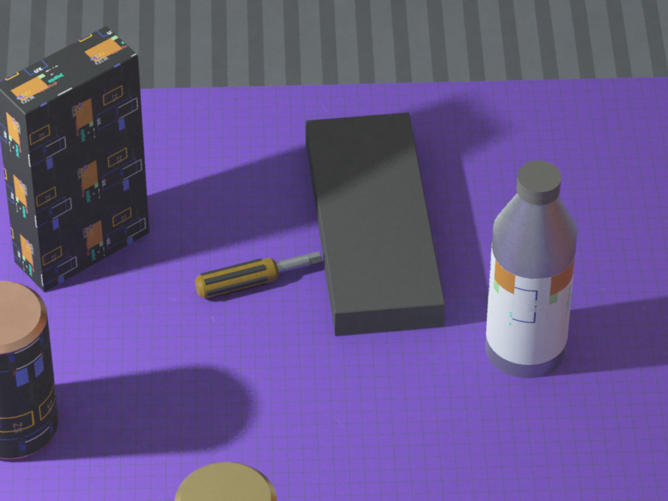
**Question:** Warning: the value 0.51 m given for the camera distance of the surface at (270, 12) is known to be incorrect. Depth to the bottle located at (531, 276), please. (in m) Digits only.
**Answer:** 2

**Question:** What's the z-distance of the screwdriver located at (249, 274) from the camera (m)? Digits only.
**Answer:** 2.12

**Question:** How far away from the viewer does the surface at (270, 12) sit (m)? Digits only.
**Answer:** 3.64

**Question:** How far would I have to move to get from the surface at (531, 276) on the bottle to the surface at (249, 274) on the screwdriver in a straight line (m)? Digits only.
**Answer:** 0.24

